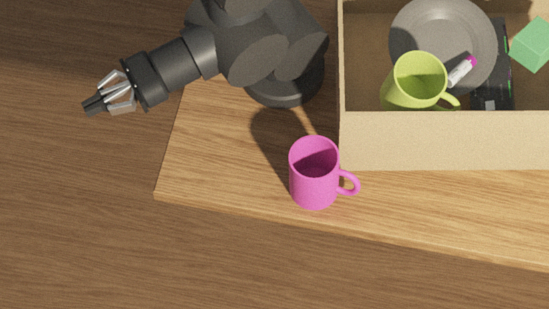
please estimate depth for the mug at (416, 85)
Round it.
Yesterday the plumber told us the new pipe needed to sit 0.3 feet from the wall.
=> roughly 6 feet
